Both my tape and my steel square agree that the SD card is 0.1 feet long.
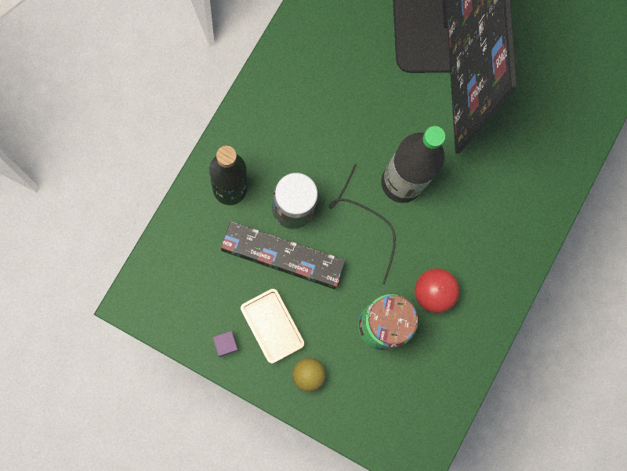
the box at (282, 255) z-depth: 5.2 feet.
